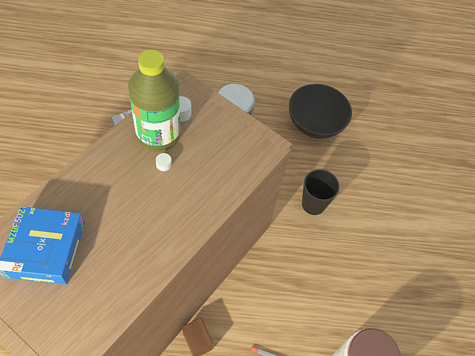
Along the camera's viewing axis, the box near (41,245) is 60 cm out.
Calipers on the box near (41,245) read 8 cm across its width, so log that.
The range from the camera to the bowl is 115 cm.
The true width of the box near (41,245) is 8 cm.
